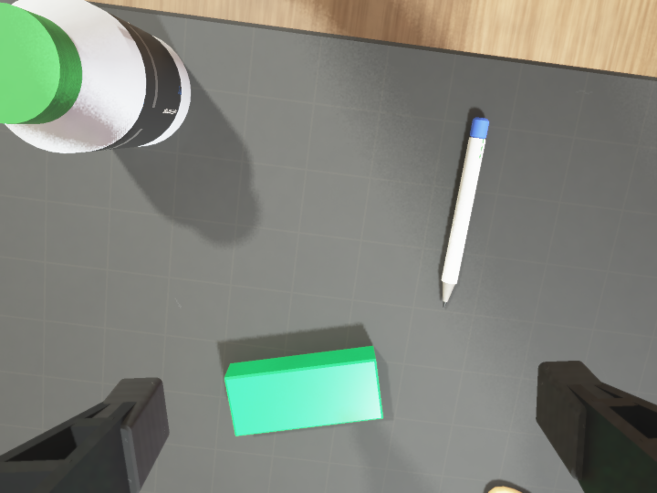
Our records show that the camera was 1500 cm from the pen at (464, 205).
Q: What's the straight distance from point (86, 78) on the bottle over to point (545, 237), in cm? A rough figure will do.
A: 20 cm
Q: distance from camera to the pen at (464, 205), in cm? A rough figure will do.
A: That 1500 cm doesn't fit this picture. I'd estimate 24 cm.
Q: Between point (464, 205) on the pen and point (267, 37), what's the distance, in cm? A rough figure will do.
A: 11 cm
